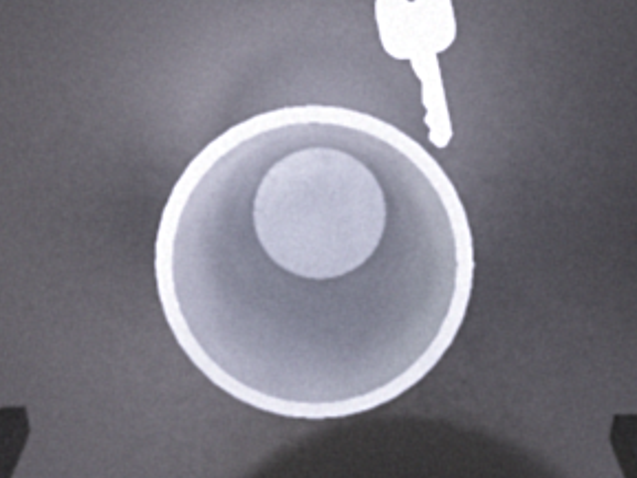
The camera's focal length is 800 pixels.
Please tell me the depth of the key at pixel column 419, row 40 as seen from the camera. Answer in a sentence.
It's about 24.2 cm away.
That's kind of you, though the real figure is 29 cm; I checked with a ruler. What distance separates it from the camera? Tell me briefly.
Based on your figure, 29 cm.
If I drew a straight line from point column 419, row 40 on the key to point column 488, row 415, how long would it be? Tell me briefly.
14.6 cm
